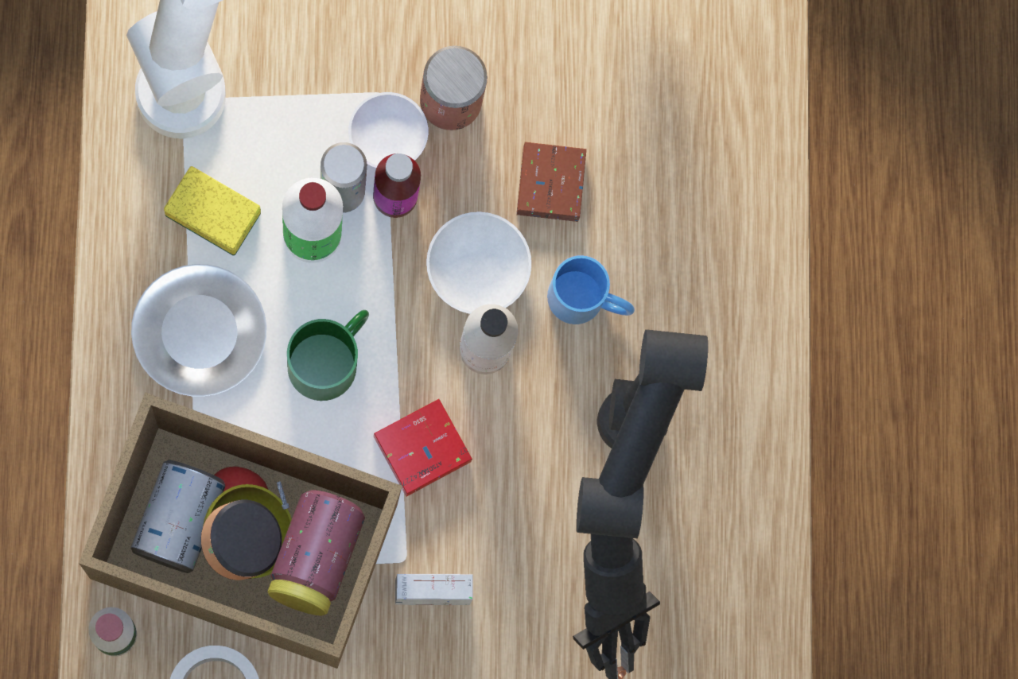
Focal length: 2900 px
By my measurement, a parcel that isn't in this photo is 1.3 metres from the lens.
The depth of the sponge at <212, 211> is 3.35 metres.
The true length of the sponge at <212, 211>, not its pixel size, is 0.1 metres.
